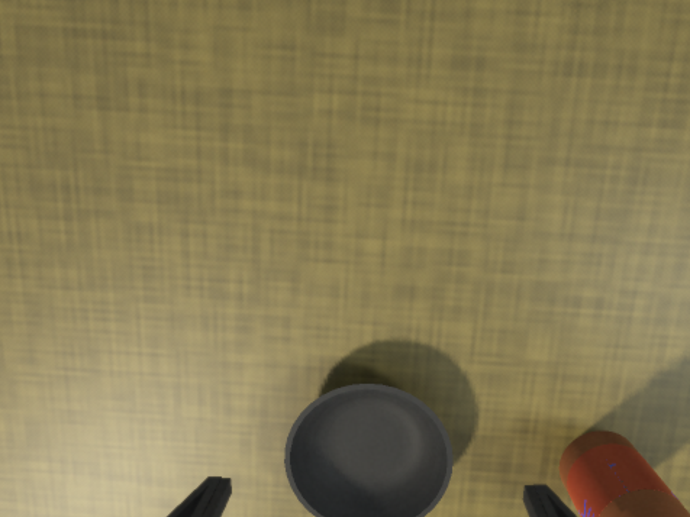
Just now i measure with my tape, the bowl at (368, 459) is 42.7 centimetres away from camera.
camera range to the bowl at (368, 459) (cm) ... 42.7
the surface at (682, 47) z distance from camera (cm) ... 36.1
